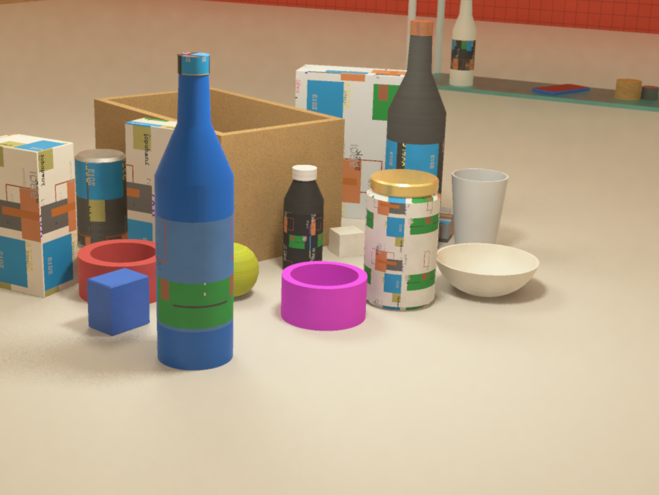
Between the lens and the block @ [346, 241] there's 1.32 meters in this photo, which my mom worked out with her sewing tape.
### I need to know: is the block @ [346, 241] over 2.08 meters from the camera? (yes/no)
no

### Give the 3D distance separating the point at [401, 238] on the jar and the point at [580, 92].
1.56 meters

